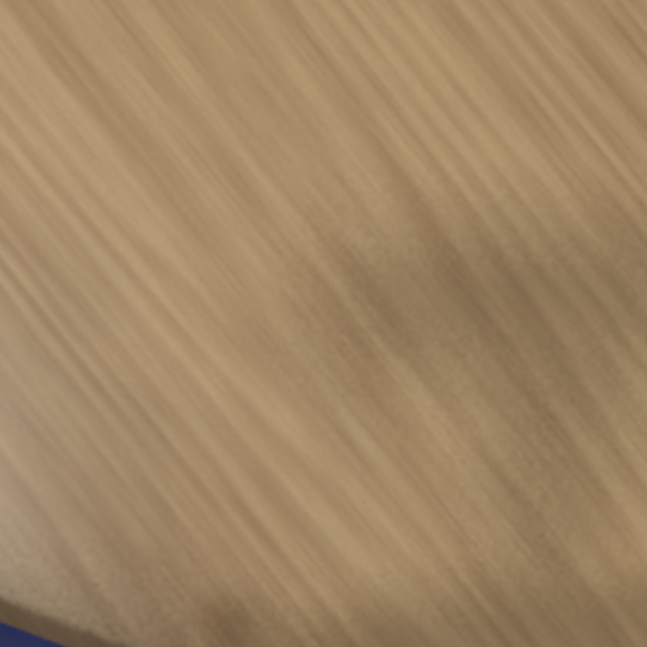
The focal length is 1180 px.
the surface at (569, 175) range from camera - 271 millimetres
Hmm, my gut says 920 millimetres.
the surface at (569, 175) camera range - 271 millimetres
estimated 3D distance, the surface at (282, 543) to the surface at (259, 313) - 48 millimetres
